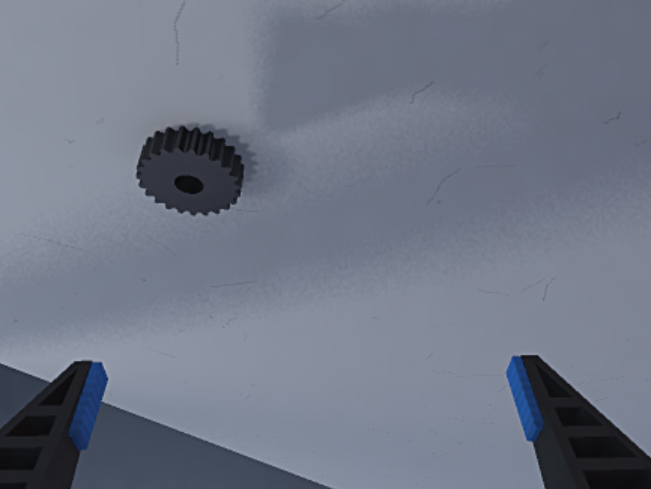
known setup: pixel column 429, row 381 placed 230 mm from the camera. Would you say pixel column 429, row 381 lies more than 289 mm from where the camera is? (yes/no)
no
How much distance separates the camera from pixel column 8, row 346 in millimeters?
approximately 216 mm
